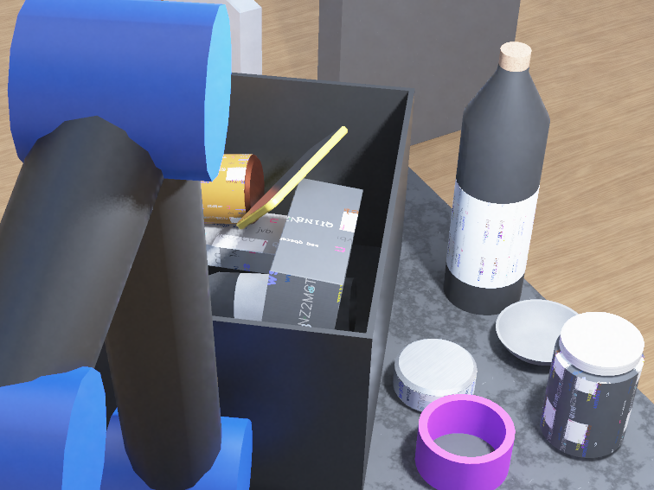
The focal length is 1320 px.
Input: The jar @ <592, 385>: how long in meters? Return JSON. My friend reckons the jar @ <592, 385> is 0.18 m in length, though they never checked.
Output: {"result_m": 0.15}
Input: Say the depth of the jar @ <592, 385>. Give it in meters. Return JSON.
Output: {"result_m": 1.24}
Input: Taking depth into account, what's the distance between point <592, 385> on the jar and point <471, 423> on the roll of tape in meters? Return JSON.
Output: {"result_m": 0.14}
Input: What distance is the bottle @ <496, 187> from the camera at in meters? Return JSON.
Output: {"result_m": 1.36}
